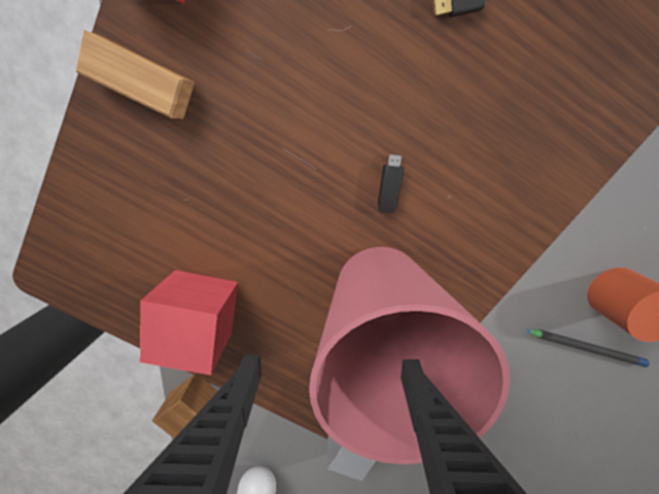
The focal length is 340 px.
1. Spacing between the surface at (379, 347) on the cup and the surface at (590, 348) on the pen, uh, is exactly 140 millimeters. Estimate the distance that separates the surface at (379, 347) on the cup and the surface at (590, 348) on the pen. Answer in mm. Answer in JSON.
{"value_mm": 140}
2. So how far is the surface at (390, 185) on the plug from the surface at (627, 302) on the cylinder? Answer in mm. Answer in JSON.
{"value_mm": 142}
